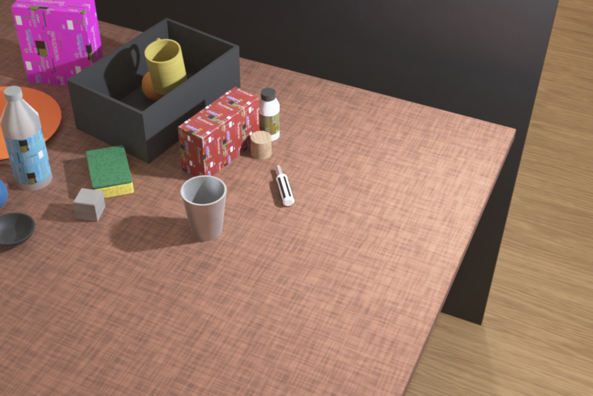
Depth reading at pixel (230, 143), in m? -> It's roughly 1.7 meters from the lens.
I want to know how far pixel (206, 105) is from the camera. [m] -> 1.81 meters.
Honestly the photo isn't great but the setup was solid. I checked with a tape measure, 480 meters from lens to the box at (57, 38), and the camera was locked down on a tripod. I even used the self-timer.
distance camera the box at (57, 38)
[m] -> That 480 meters doesn't fit this picture. I'd estimate 1.84 meters.
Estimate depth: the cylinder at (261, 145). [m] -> Maybe 1.71 meters.
